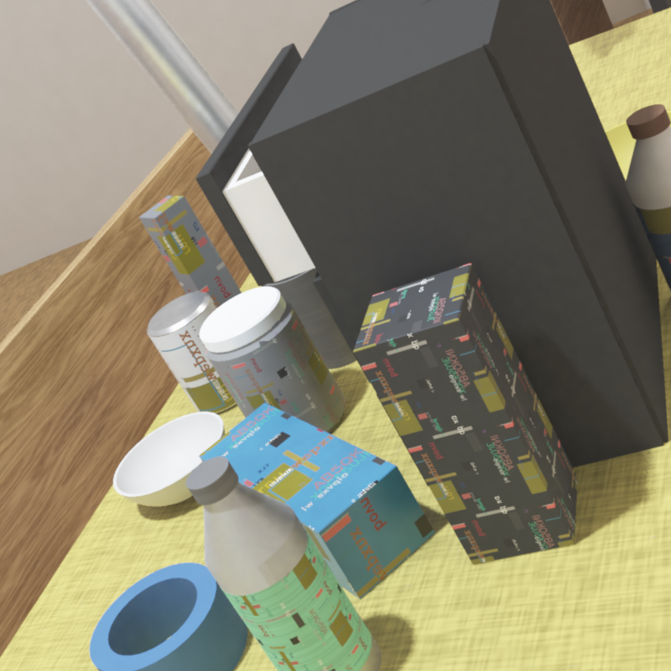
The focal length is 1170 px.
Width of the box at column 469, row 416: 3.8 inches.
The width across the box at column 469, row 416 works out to 3.8 inches.
